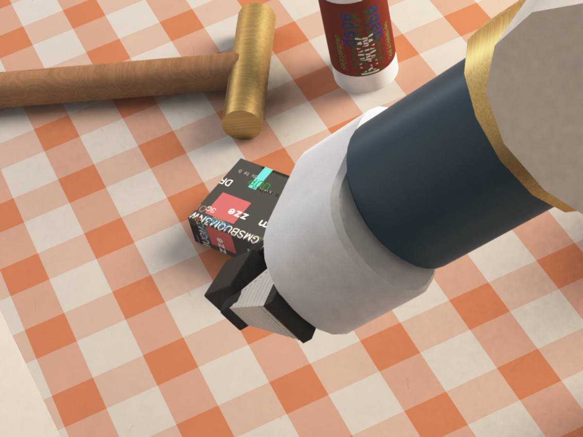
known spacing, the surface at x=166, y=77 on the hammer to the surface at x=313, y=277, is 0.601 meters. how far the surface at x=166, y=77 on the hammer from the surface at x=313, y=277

0.601 meters

